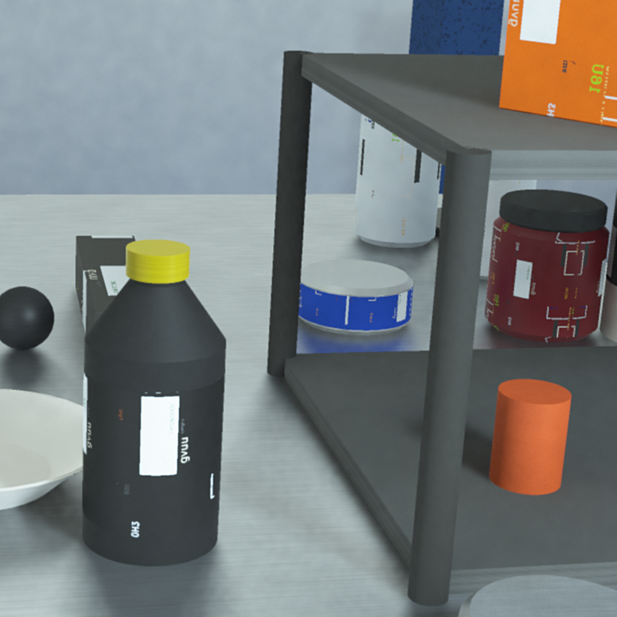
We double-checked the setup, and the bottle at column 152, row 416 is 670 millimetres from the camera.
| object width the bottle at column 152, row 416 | 66 millimetres. |
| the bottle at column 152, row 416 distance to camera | 670 millimetres. |
